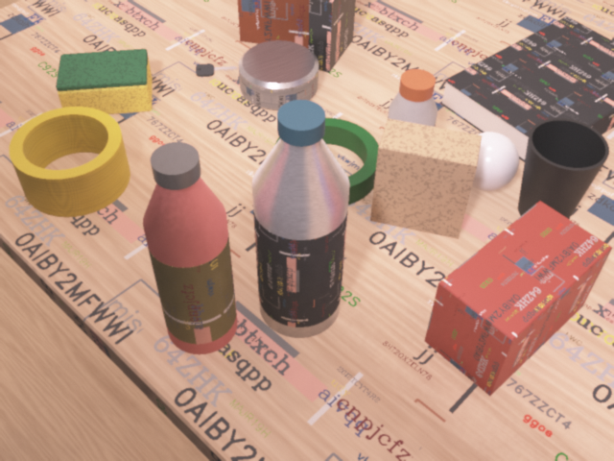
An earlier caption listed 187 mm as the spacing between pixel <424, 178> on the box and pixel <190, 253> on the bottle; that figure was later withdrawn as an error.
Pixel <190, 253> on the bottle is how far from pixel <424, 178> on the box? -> ~225 mm
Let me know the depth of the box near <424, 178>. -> ~599 mm
